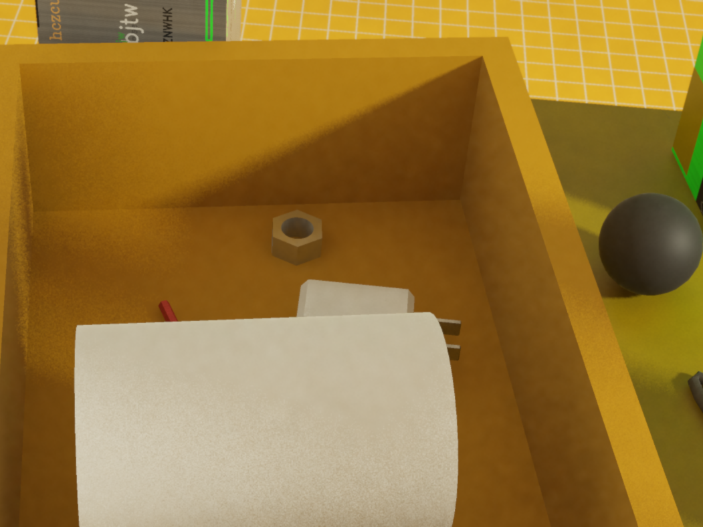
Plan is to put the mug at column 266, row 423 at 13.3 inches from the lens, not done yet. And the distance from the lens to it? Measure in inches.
15.9

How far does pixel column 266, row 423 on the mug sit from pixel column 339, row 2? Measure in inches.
78.1

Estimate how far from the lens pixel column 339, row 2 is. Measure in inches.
92

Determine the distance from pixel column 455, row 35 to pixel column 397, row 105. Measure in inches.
68.2

